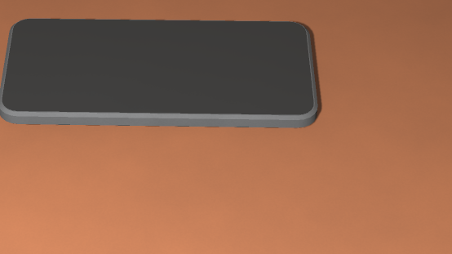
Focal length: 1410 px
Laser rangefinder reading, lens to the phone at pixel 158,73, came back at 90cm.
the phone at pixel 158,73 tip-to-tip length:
20cm
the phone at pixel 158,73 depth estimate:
90cm
